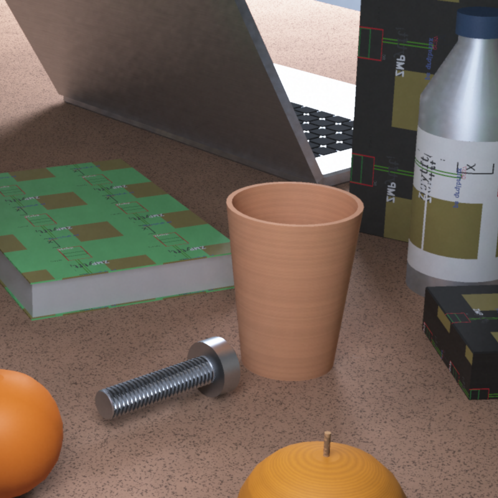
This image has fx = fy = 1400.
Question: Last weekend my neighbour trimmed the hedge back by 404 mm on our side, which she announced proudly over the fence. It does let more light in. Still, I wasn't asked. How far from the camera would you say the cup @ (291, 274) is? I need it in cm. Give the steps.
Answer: True size: about 6.1 cm
Edge pixels: (234, 281), (348, 281)
Size in pixels = 348 - 234 = 114 px
Distance = focal length * true size / size in pixels = 1400 * 6.1 / 114 = 74.9 cm
